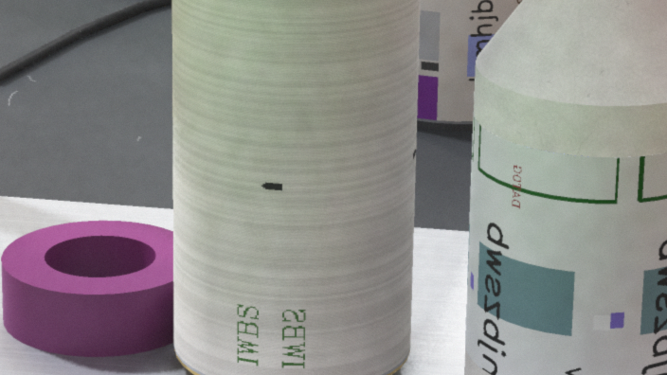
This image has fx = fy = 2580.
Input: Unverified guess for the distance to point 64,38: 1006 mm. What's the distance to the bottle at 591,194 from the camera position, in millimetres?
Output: 650
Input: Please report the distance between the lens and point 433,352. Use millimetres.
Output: 732
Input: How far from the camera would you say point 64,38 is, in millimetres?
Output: 1043
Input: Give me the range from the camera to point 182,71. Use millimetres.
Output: 681
